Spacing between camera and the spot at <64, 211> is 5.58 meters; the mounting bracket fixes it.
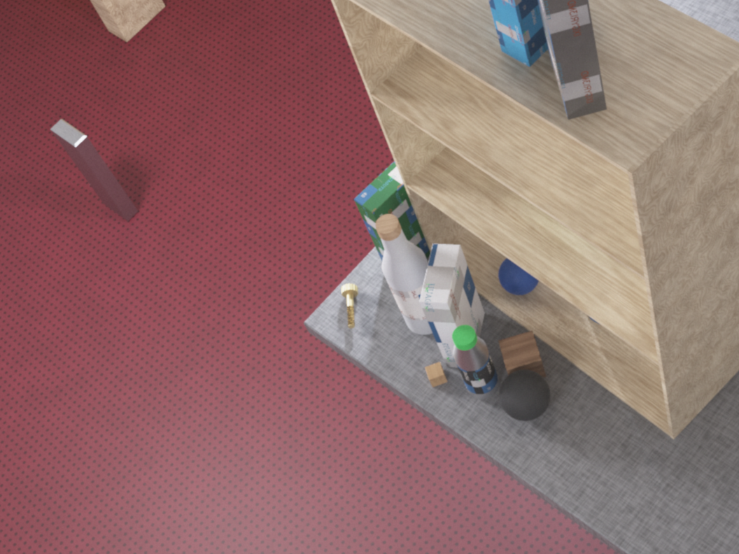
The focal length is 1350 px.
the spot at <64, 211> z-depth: 5.58 meters
